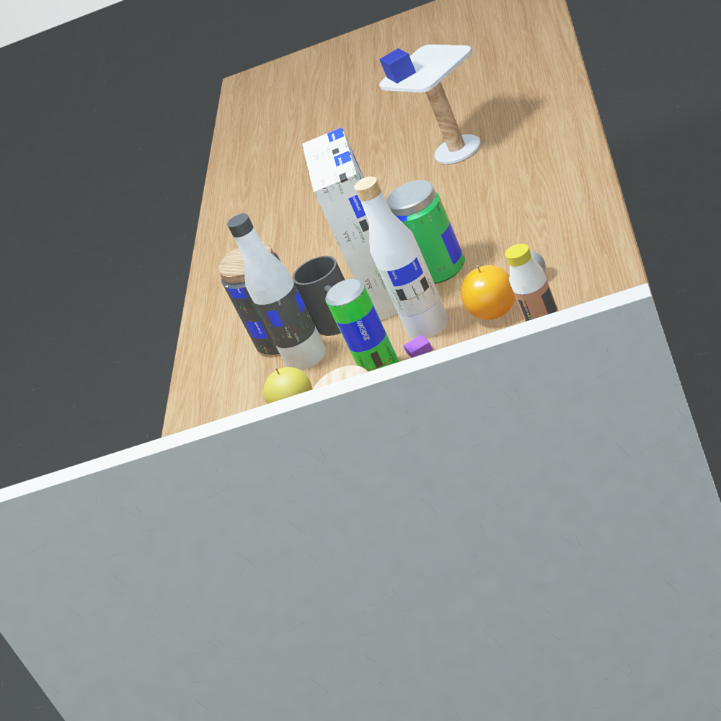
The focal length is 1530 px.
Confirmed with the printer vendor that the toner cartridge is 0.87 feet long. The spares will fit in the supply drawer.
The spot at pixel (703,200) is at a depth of 11.7 feet.
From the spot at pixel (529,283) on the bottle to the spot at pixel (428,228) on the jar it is 0.8 feet.
